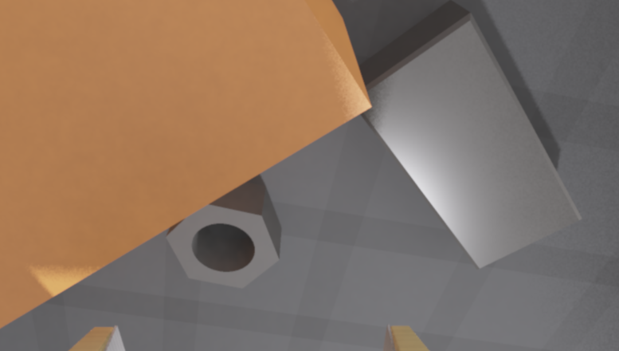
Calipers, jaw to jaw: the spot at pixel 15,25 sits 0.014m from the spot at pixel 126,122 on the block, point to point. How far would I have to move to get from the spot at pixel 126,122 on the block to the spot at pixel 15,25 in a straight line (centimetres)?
1.4
